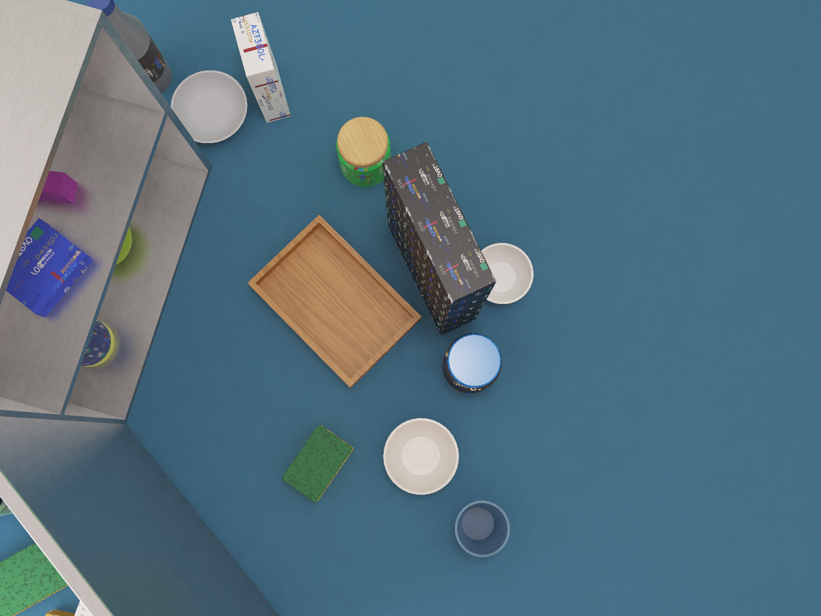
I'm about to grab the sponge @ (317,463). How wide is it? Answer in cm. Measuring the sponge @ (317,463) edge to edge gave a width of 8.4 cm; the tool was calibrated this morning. Based on your figure, 8.4 centimeters.
